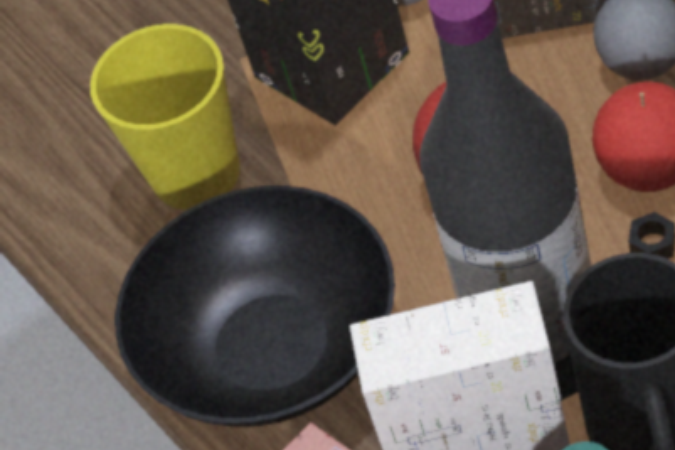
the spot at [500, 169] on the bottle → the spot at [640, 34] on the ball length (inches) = 10.7
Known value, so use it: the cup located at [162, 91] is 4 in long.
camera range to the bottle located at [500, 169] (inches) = 40.1
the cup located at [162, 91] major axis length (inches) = 4
